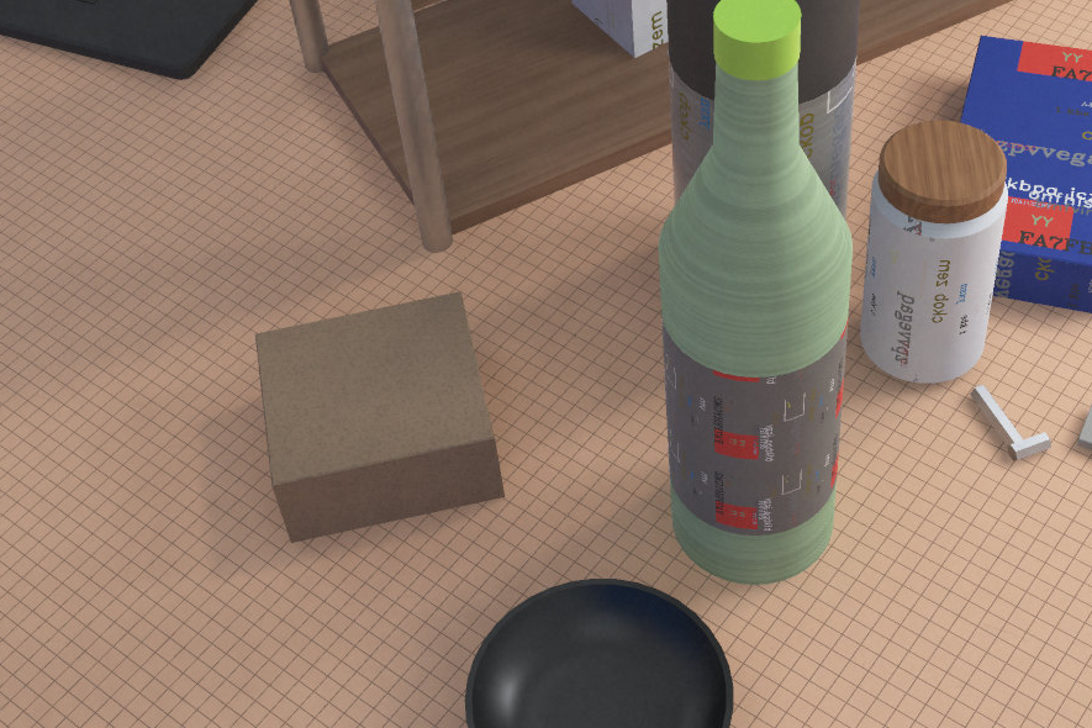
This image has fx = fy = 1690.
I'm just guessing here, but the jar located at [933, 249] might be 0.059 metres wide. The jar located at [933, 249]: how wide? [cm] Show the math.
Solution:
Depth ≈ 79.1 cm
Opposite edges: (868, 246), (997, 256)
Size in pixels = sqrt((997 - 868)^2 + (256 - 246)^2) = 129 px
True size = depth * size in pixels / focal length = 79.1 * 129 / 1690 = 6.0 cm
